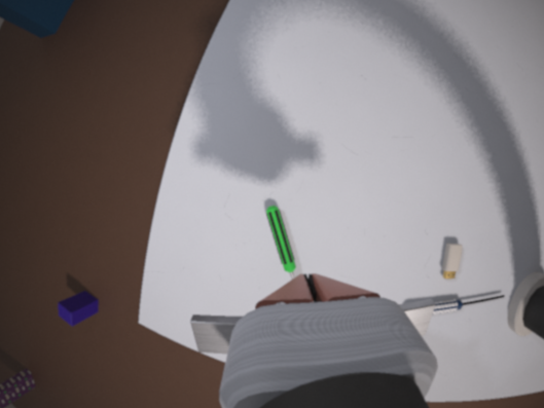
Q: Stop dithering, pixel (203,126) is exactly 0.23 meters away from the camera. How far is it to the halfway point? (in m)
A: That comes to 0.115 meters.
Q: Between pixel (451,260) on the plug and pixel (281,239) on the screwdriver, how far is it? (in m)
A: The direct distance between pixel (281,239) on the screwdriver and pixel (451,260) on the plug works out to 0.164 meters.
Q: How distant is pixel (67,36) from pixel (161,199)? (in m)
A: Pixel (161,199) and pixel (67,36) are 1.72 meters apart.
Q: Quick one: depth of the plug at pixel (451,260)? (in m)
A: Along the camera's viewing axis, the plug at pixel (451,260) is 0.193 meters out.
